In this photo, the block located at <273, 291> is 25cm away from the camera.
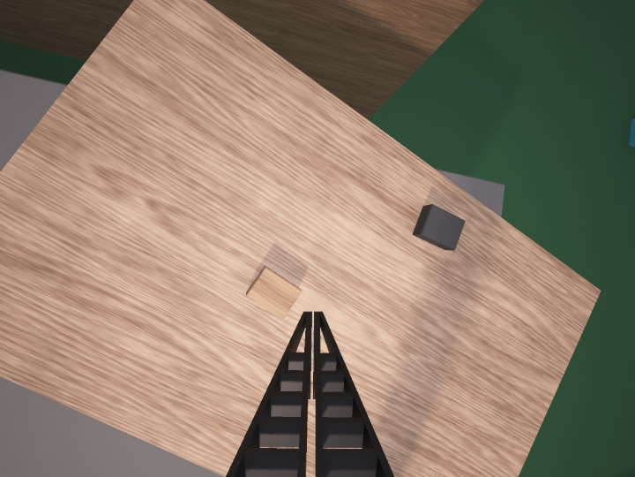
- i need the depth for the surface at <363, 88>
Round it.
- About 68cm
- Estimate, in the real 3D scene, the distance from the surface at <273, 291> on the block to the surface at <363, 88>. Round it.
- About 57cm
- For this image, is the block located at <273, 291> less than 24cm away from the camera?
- No
